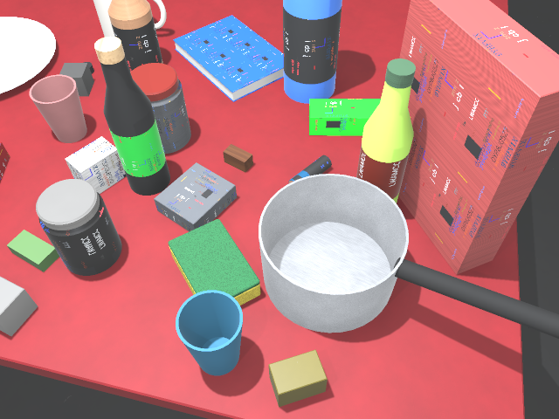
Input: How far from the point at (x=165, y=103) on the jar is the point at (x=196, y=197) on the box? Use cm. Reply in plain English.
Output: Measured in 3D, the distance from the point at (x=196, y=197) on the box to the point at (x=165, y=103) on the jar is 14 cm.
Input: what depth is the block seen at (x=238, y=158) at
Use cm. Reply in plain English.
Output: The block seen at (x=238, y=158) sits 77 cm from the camera.
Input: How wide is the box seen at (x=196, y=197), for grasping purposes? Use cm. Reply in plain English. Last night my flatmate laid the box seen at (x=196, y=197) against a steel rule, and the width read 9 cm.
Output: The width across the box seen at (x=196, y=197) works out to 9 cm.
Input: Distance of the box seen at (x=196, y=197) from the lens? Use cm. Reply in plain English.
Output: Relative to the camera, the box seen at (x=196, y=197) sits at a depth of 71 cm.
